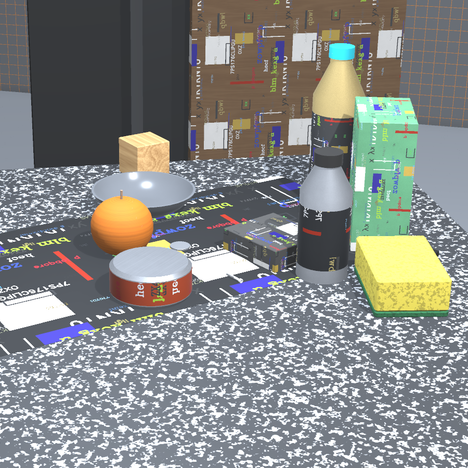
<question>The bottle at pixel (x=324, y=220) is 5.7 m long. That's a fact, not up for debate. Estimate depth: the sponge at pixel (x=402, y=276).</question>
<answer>roughly 44.2 in</answer>
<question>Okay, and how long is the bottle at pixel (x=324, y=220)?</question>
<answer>I think there's been a mix-up: it looks like 5.7 in, not 5.7 m.</answer>
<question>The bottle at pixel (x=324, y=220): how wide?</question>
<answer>roughly 2.1 in</answer>
